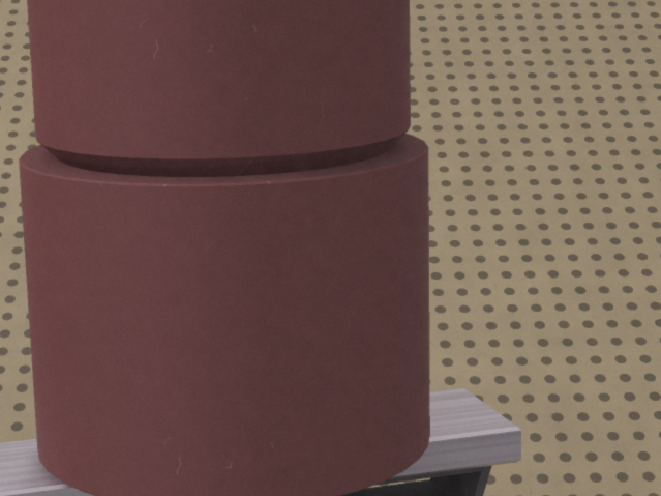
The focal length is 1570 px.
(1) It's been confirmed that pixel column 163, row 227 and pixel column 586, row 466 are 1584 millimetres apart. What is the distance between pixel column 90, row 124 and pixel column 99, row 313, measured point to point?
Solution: About 26 millimetres
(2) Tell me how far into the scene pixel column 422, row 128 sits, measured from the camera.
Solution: About 2173 millimetres
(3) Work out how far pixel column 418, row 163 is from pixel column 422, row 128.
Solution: About 1957 millimetres
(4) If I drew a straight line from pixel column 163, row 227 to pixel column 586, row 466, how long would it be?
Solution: 1584 millimetres
